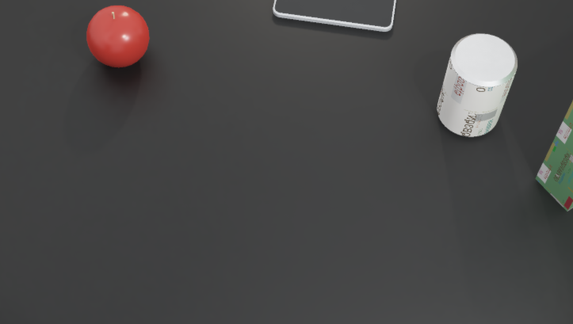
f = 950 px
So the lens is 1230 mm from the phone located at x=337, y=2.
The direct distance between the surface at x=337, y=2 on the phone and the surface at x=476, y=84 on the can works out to 263 mm.
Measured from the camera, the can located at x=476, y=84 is 1045 mm away.
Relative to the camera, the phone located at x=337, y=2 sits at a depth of 1230 mm.
